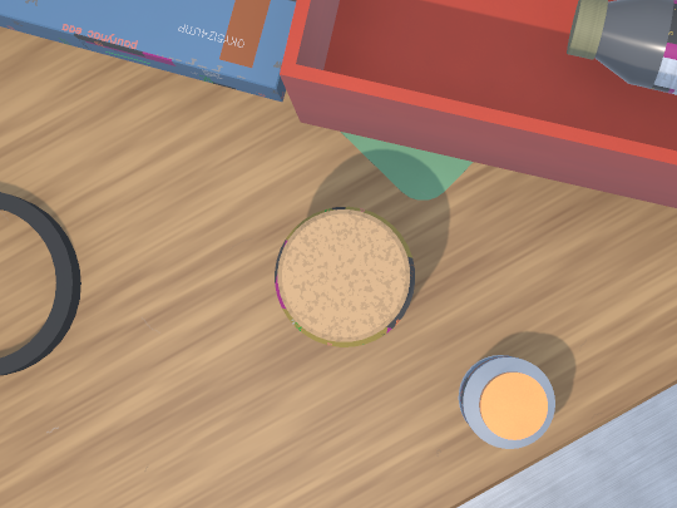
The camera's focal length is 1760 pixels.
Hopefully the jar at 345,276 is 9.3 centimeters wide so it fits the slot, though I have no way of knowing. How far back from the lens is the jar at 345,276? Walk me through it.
Actual size ~ 5.9 cm
Endpoints: (275, 277), (414, 277)
Size in pixels = 414 - 275 = 139 px
Depth = focal length * actual size / size in pixels = 1760 * 5.9 / 139 = 74.7 cm
